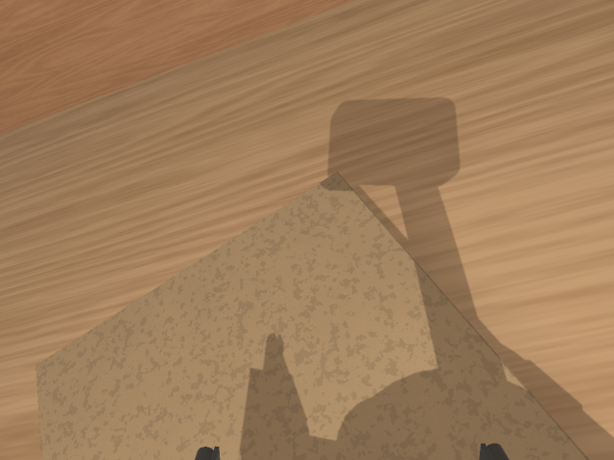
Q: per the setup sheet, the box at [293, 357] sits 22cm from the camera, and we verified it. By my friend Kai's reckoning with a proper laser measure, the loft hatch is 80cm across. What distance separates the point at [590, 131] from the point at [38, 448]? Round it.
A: 44cm
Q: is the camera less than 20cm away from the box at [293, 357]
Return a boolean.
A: false
